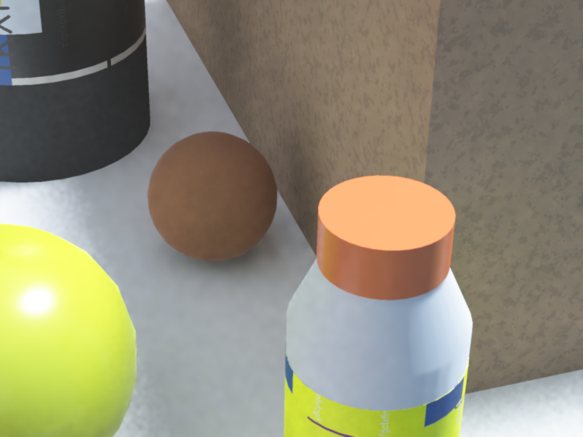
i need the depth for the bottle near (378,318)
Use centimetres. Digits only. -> 27.5
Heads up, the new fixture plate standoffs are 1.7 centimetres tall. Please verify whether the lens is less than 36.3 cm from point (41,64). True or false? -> false
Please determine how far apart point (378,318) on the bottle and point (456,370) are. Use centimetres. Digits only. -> 2.5
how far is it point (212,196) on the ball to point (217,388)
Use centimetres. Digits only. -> 6.3
